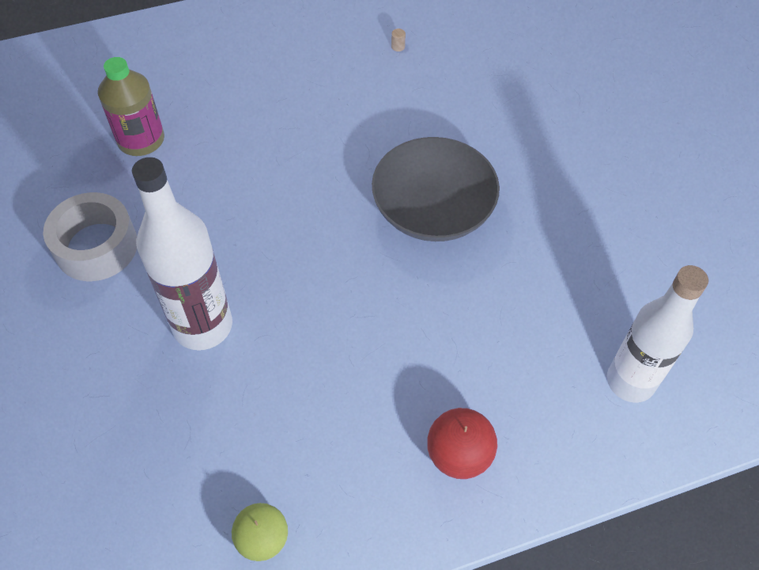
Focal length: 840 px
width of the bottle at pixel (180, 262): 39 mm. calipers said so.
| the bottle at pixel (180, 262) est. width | 39 mm |
